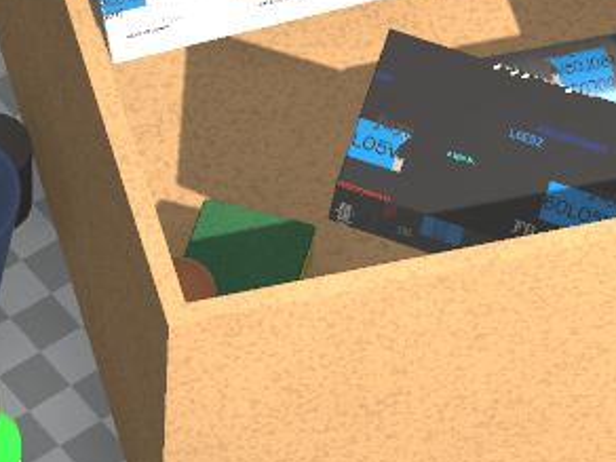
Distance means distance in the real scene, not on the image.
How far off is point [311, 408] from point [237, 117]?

Approximately 0.31 meters.

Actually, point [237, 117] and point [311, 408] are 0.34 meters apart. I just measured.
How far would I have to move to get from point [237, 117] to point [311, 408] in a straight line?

0.34 meters.

